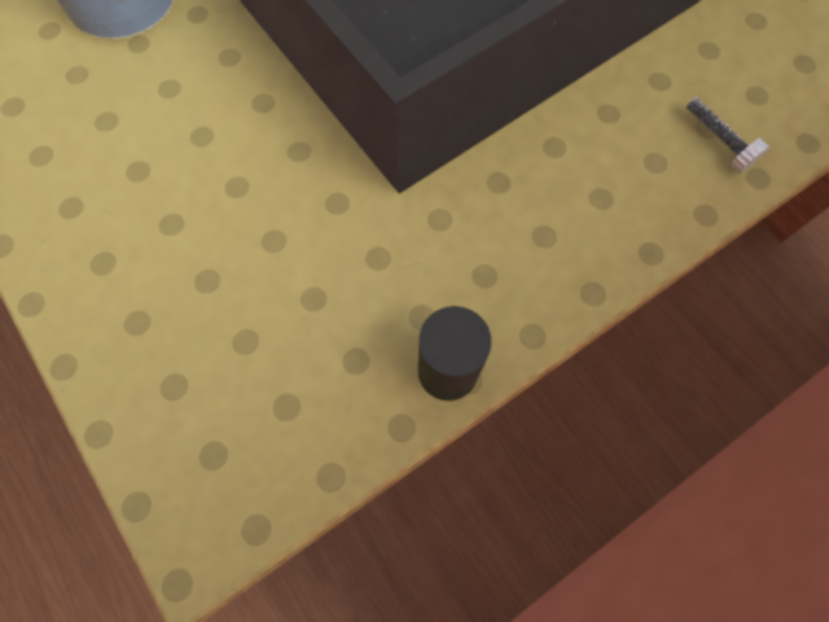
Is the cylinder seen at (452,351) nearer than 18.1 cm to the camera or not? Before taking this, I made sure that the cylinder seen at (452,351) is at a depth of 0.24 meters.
No
